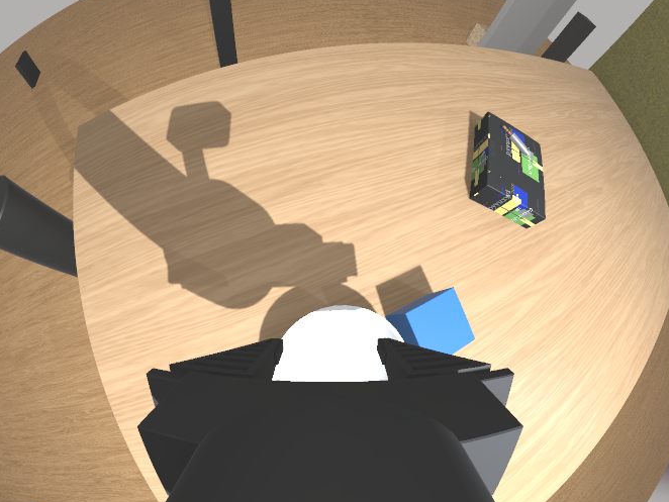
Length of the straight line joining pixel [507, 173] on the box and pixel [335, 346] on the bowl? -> 23.9 centimeters.
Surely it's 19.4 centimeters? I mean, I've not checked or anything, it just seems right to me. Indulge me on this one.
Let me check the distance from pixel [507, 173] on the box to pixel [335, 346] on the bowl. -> 23.9 centimeters.
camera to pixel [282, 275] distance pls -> 22.5 centimeters.
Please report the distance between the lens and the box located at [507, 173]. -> 25.2 centimeters.
